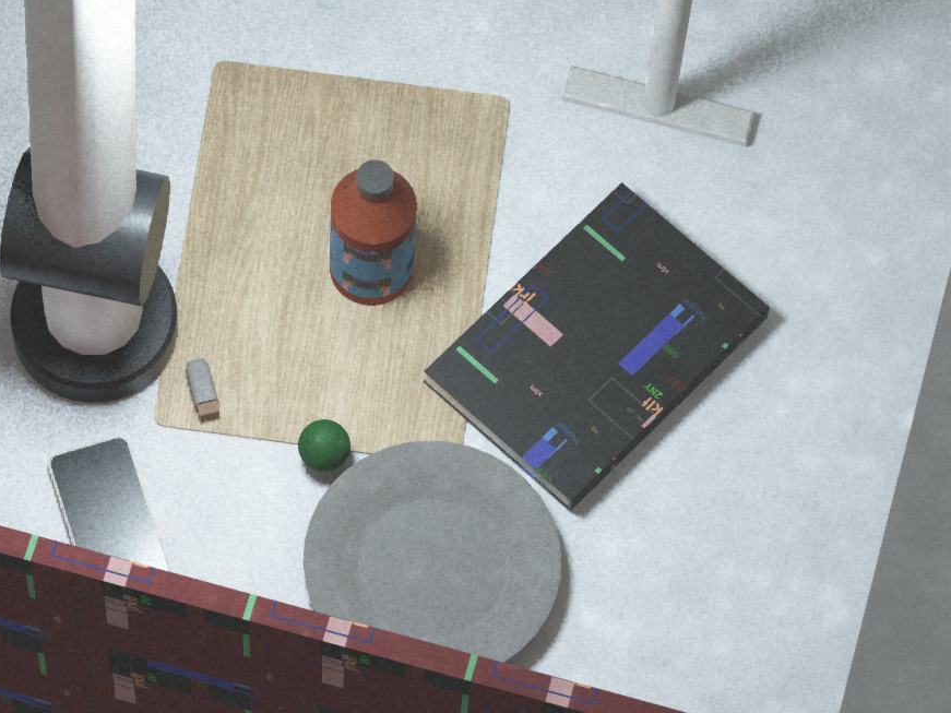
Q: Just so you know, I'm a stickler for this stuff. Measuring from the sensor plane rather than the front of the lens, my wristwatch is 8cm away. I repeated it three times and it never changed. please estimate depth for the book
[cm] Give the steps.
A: Real size ≈ 24.6 cm
Edge pixels: (493, 444), (696, 245)
Apparent size = √((696 − 493)² + (444 − 245)²) = 284 px
Focal length ≈ 4390 px
Depth = focal length × real size ÷ apparent size = 4390 × 24.6 ÷ 284 = 380.3 cm
